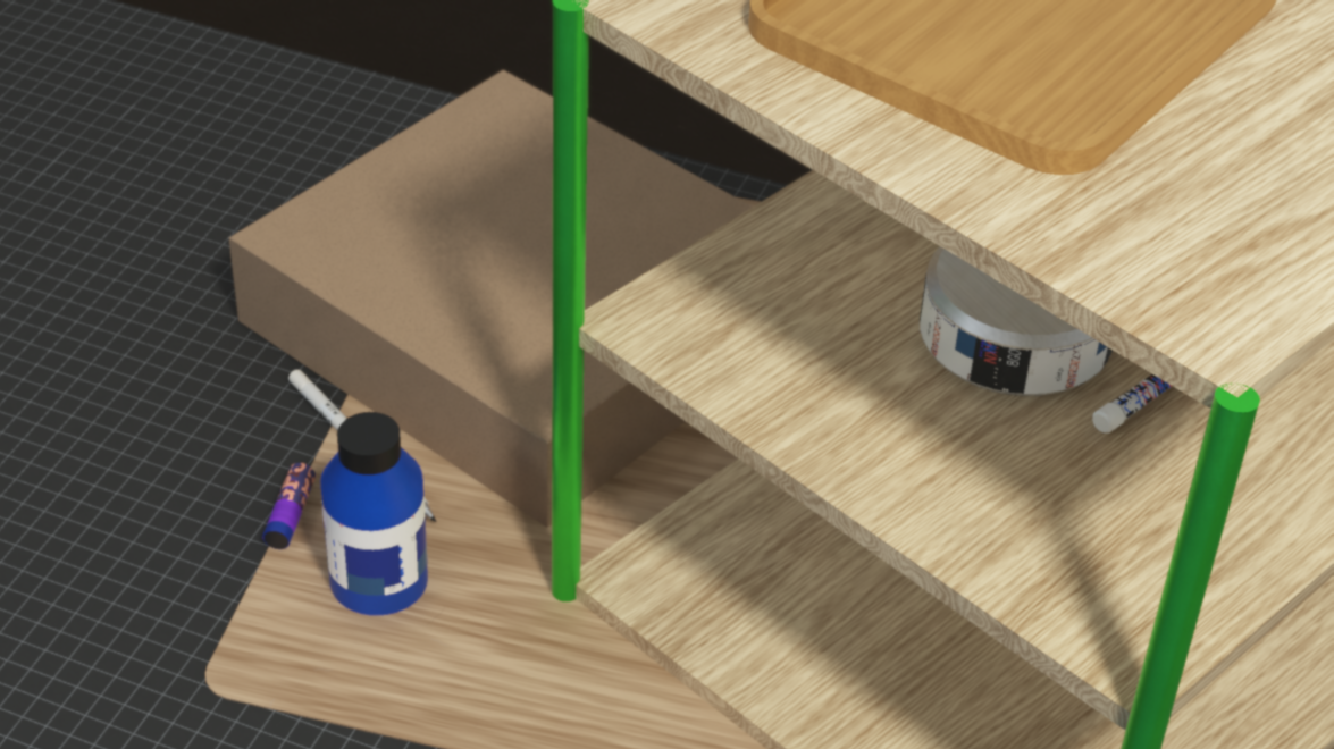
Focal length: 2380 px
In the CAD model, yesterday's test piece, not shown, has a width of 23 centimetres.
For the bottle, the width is 4.8 centimetres.
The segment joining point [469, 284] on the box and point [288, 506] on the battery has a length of 15.7 centimetres.
